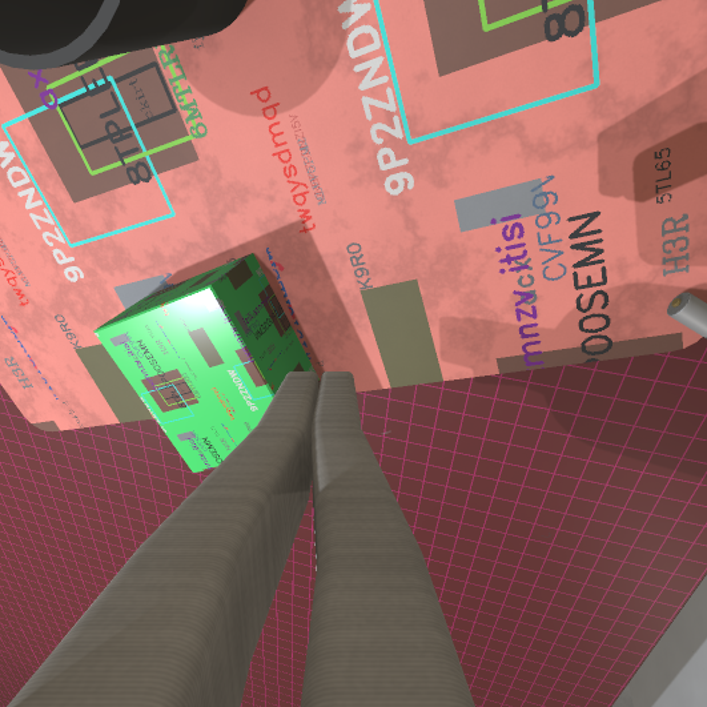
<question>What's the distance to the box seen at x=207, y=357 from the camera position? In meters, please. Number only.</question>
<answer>0.206</answer>
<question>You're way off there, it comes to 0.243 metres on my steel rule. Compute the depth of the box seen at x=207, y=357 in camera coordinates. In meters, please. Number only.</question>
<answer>0.243</answer>
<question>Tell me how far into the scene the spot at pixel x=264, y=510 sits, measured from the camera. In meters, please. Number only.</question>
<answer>0.084</answer>
